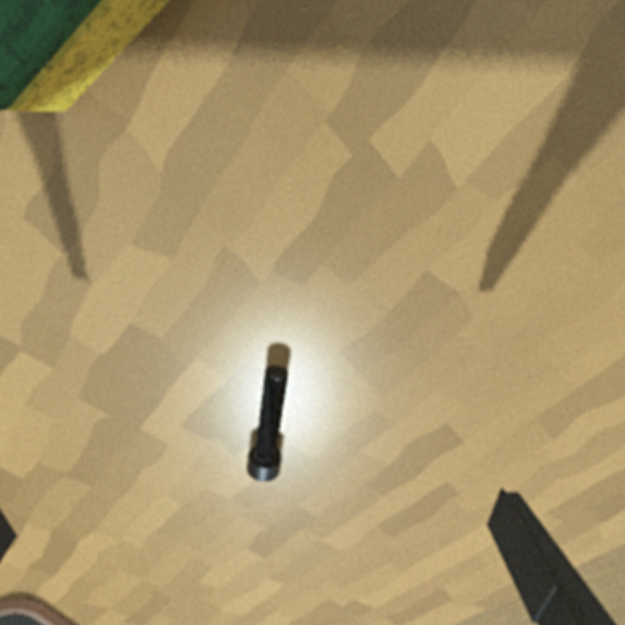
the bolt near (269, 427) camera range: 12.9 centimetres
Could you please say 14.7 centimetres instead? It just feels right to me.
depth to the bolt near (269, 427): 12.9 centimetres
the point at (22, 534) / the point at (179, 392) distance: 11.3 centimetres
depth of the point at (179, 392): 13.6 centimetres
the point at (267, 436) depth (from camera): 13.1 centimetres
